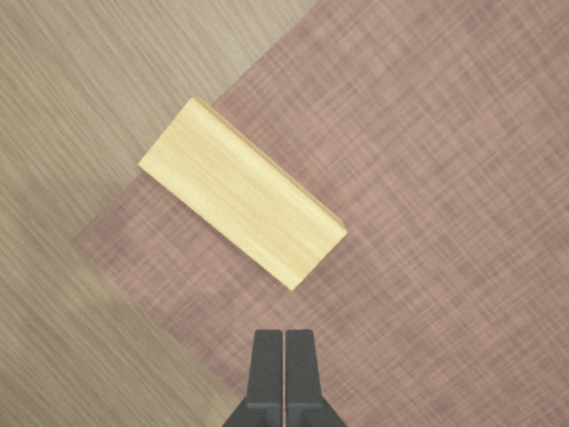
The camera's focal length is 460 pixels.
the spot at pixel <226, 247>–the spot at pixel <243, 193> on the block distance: 4.2 cm
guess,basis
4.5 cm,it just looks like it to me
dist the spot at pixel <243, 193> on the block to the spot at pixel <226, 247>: 4.2 cm
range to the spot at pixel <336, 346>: 24.9 cm
